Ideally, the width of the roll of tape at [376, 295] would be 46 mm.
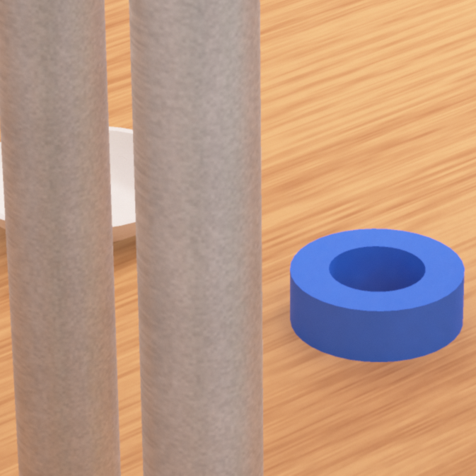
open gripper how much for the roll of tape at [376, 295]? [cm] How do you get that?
Depth ≈ 91.3 cm
Endpoints: (290, 295), (463, 295)
Span in pixels = 463 − 290 = 173 px
Focal length ≈ 2790 px
Actual span = depth × span in pixels / focal length = 91.3 × 173 / 2790 = 5.7 cm
